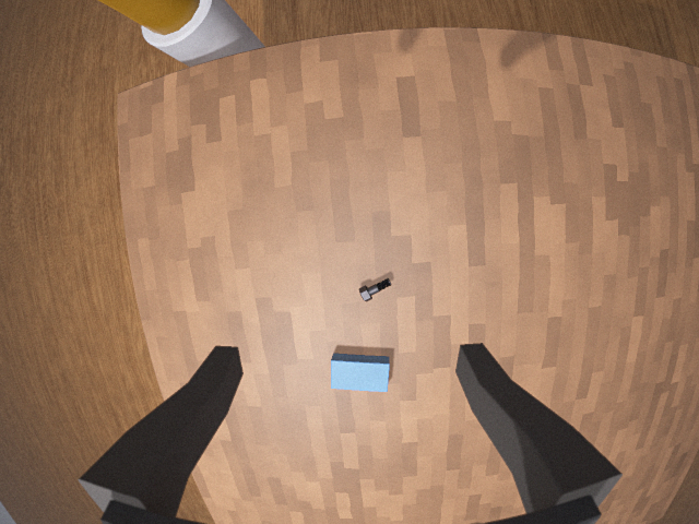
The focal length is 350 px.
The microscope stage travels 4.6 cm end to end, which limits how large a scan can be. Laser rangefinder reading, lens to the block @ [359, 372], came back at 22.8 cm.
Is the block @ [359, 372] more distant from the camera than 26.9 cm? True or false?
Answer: False
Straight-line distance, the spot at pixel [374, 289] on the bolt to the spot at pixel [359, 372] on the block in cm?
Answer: 5.8 cm
